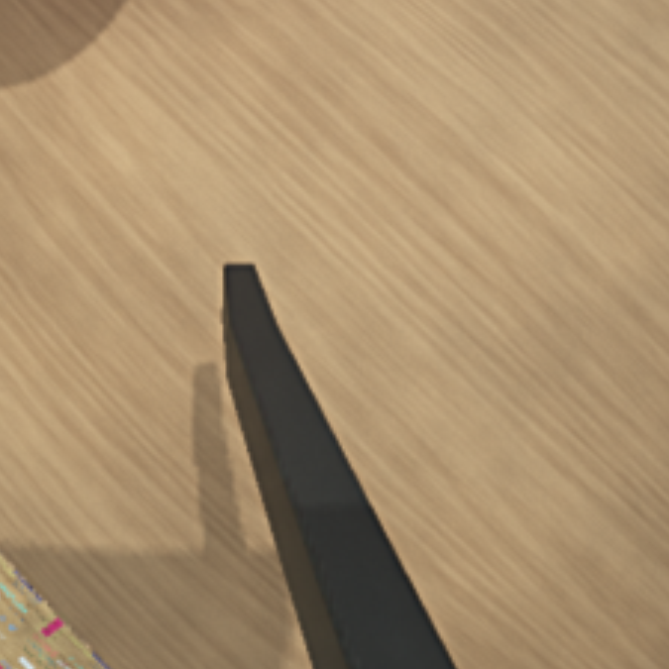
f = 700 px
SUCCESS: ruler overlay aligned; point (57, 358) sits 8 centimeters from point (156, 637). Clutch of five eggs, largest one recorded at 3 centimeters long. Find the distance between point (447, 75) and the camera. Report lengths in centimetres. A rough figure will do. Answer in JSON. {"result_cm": 17}
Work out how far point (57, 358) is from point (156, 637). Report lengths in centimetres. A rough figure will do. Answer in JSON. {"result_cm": 8}
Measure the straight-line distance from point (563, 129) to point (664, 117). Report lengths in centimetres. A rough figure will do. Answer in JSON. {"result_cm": 3}
